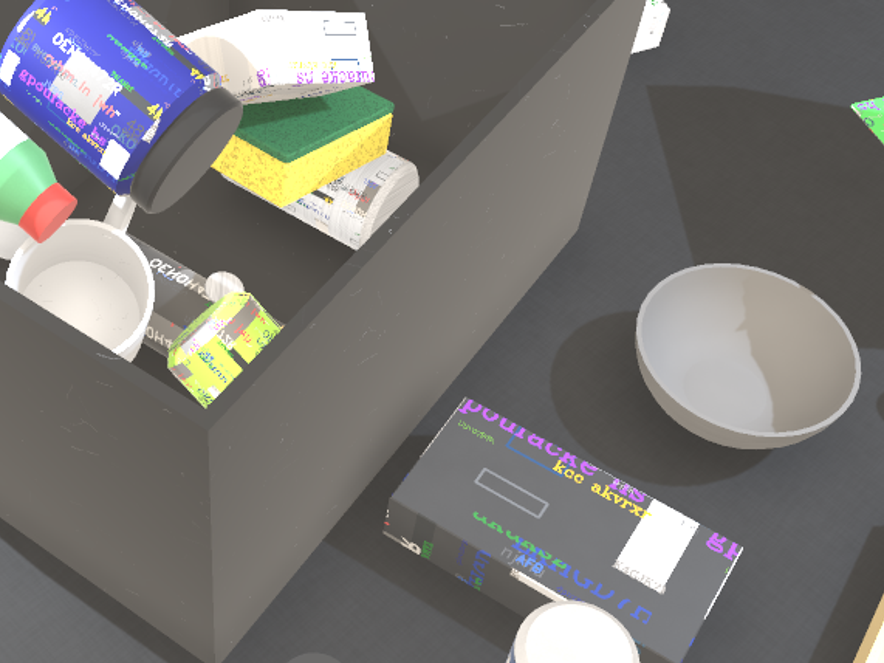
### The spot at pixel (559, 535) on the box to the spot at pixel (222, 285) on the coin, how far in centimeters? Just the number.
24

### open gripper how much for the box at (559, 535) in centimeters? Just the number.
9.1

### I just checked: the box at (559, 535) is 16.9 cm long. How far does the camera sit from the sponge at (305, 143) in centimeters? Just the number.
74.4

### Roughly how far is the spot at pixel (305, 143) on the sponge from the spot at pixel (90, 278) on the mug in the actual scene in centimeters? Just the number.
14.8

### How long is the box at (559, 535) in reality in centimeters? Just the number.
16.9

